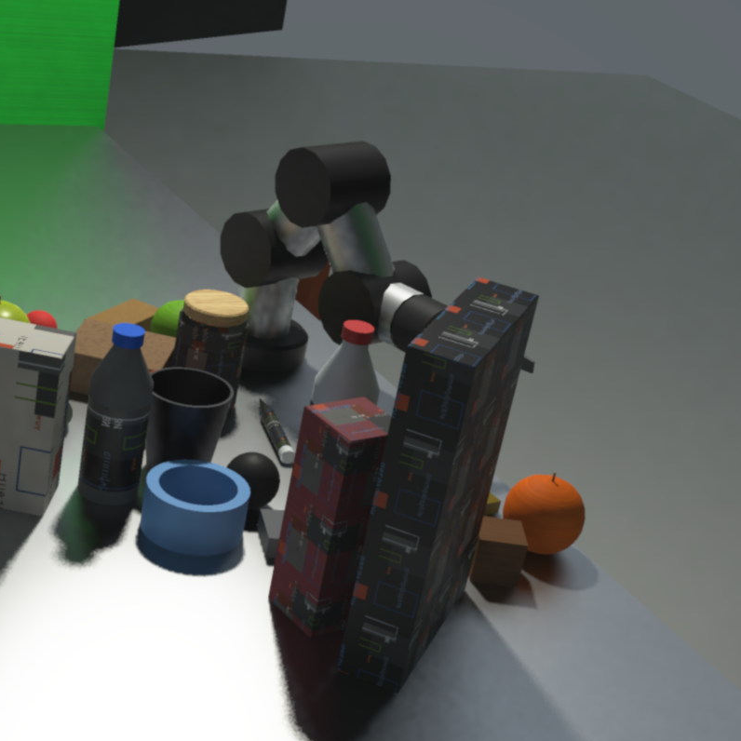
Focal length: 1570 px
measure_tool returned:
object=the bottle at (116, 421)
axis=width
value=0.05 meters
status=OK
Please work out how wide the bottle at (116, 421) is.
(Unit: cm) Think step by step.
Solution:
Actual span ≈ 5.0 cm (from the question)
No estimate is needed, so the answer is 5.0 cm.
